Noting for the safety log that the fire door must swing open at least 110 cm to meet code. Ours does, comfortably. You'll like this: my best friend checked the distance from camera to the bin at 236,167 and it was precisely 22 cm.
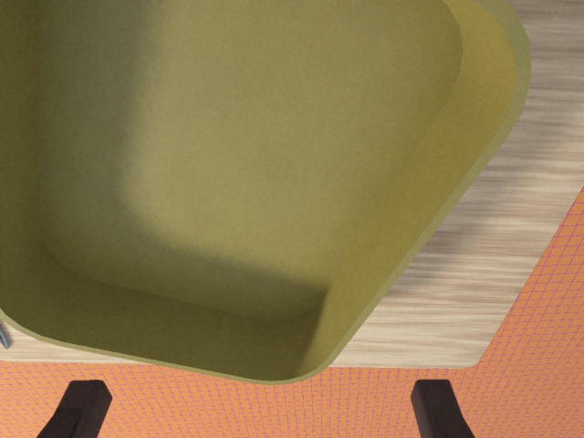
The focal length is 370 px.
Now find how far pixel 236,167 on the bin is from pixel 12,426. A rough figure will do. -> 42 cm.
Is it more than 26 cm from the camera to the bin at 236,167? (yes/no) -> No.
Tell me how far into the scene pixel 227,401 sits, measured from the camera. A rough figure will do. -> 38 cm.
